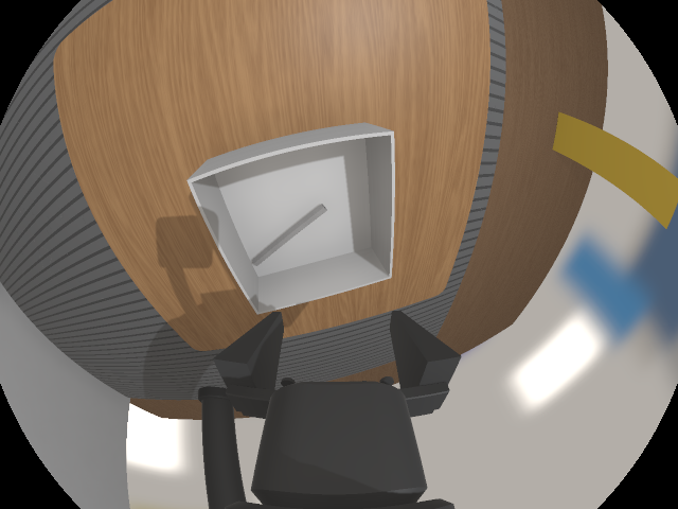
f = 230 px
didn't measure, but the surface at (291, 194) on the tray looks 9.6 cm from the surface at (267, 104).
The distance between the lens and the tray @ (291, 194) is 17 cm.
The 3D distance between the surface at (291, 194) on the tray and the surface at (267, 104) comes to 7.2 cm.
